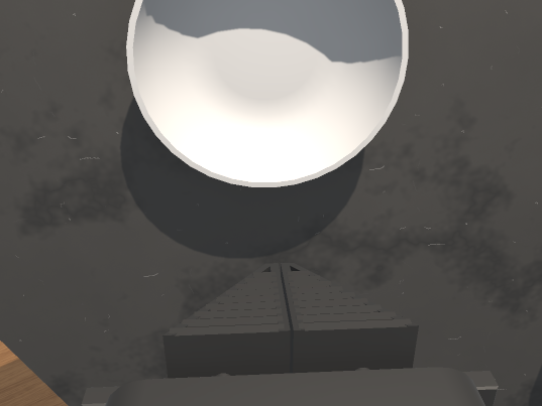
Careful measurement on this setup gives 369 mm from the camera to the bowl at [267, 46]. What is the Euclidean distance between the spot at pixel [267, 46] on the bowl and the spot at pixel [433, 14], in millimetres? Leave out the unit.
120

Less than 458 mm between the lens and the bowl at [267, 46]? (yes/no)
Yes

